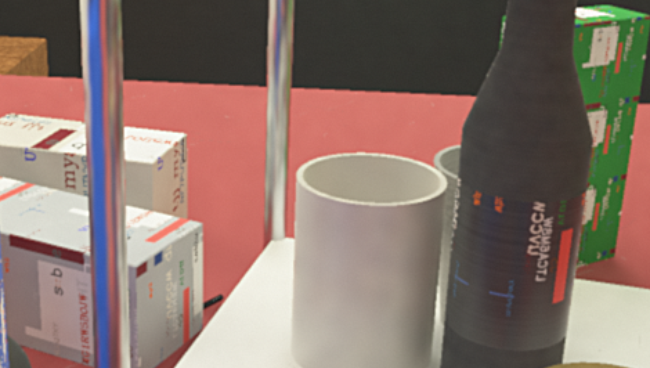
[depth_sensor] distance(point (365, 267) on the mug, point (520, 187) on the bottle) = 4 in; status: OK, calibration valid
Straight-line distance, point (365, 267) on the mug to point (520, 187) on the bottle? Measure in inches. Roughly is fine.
4

